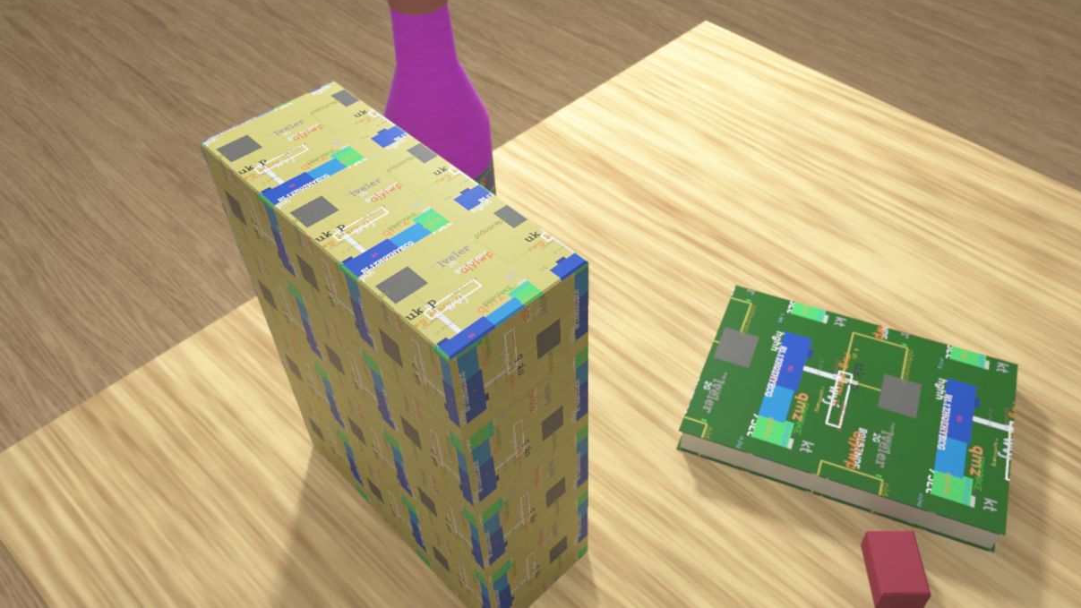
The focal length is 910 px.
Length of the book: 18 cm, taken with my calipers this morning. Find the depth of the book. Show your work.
True span = 18.0 cm, as given
Endpoints: (706, 360), (1010, 460)
Span in the image = sqrt((1010 - 706)^2 + (460 - 360)^2) = 320 px
Distance = focal length * true span / span in the image = 910 * 18.0 / 320 = 51.2 cm
